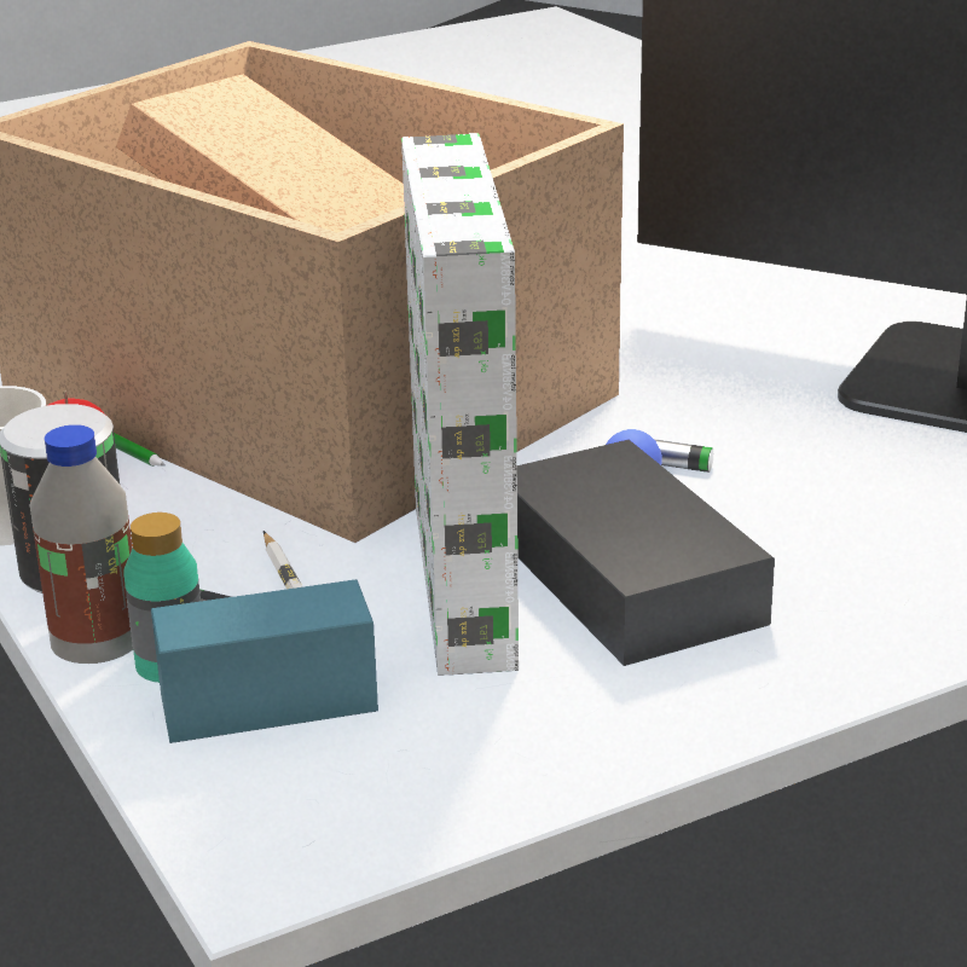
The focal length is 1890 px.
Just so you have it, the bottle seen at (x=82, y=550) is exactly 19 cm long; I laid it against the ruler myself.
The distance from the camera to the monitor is 179 cm.
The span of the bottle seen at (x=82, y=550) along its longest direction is 19 cm.
